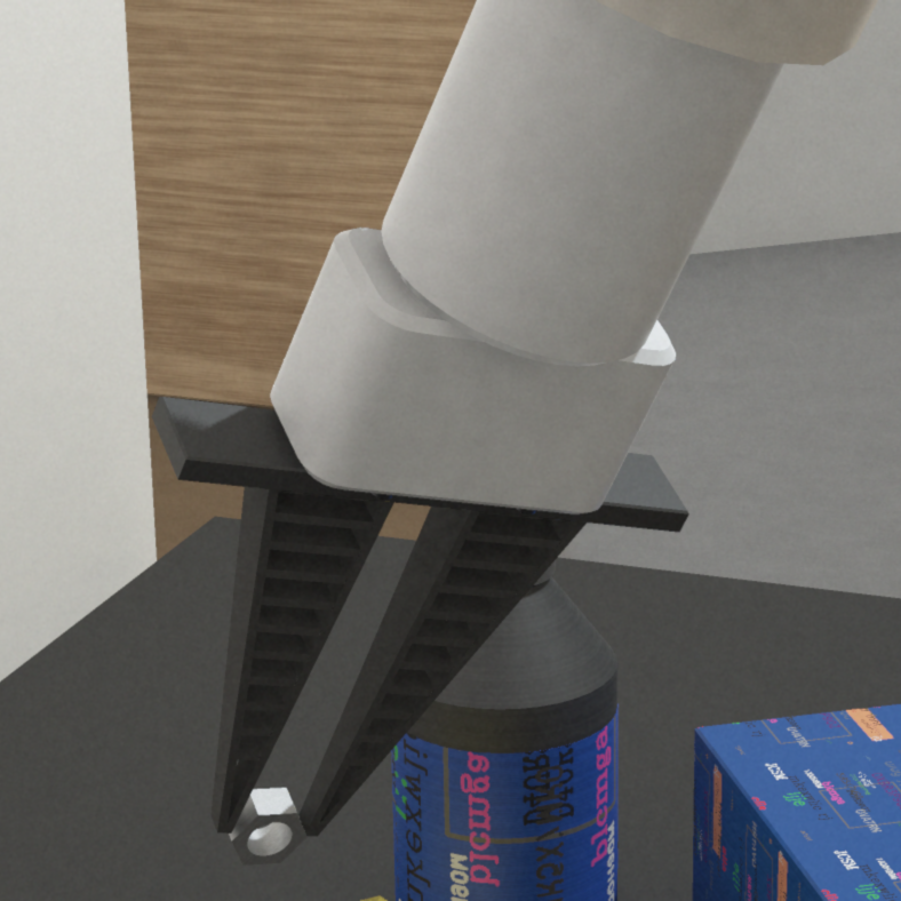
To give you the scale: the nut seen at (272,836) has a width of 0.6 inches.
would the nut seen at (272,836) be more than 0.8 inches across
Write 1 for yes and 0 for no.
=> 0
